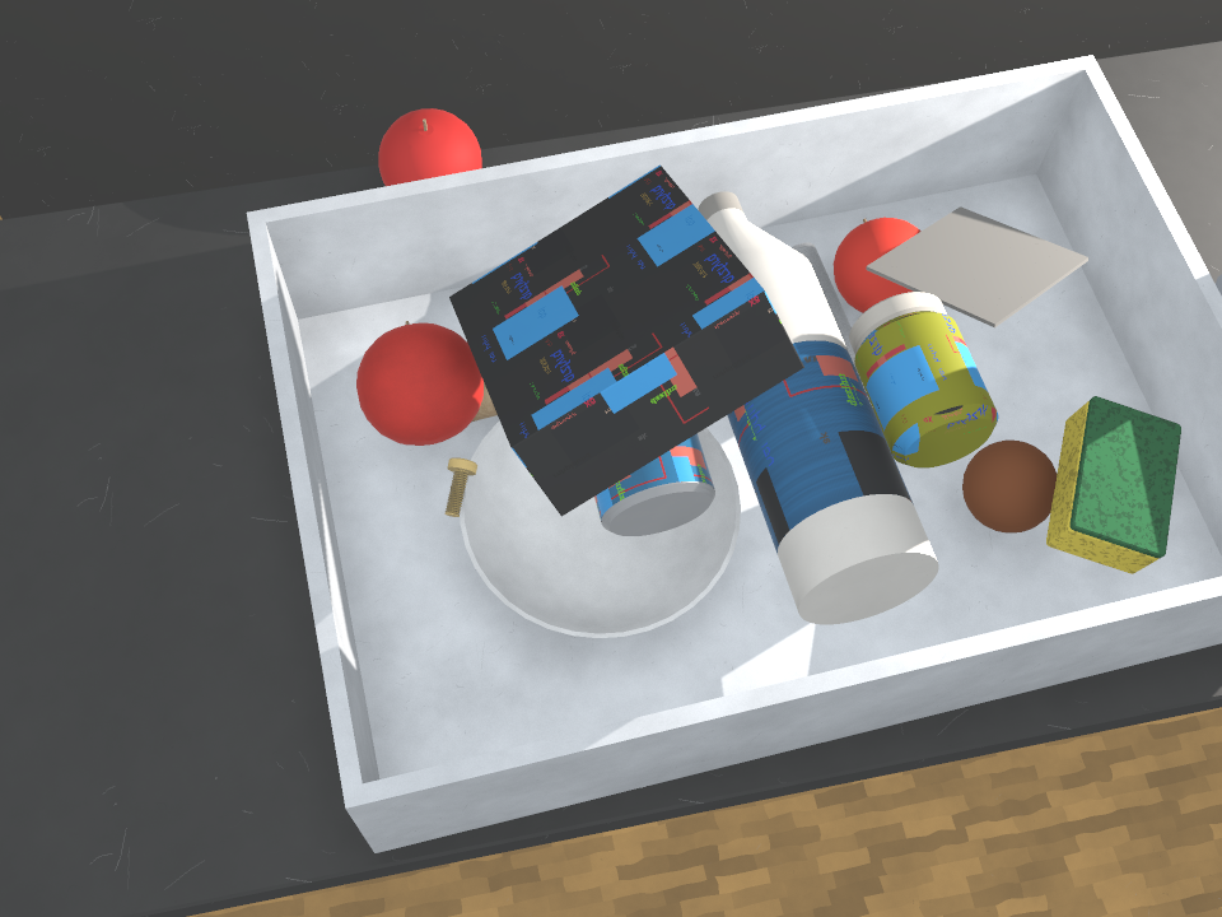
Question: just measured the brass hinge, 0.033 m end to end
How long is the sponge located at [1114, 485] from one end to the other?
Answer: approx. 0.103 m

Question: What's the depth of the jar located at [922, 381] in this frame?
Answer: approx. 0.833 m

